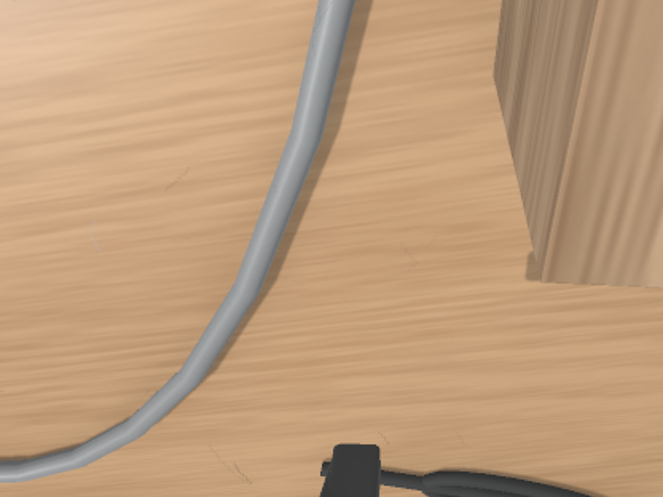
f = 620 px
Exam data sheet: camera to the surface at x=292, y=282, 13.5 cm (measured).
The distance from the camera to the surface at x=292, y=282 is 13.5 cm.
